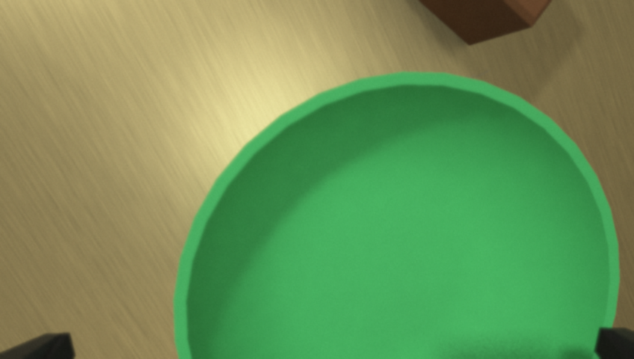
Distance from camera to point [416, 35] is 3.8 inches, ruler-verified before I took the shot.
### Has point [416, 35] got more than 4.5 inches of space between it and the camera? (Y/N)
N

